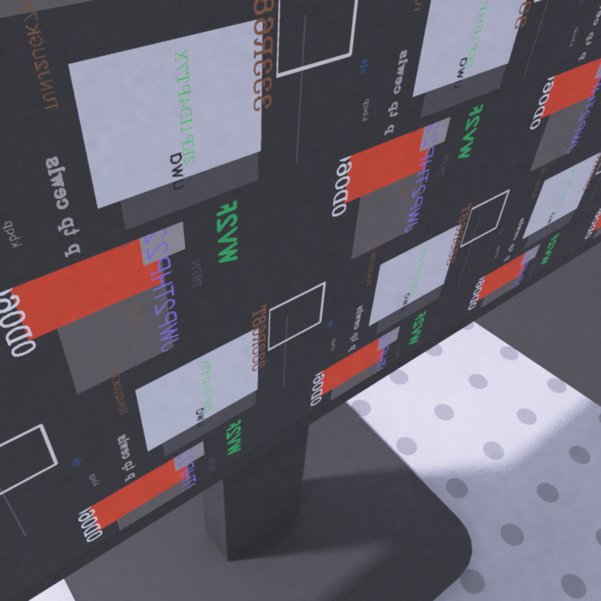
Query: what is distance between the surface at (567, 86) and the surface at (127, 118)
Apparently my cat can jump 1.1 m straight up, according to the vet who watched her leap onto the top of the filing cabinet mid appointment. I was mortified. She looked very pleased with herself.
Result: 0.21 m
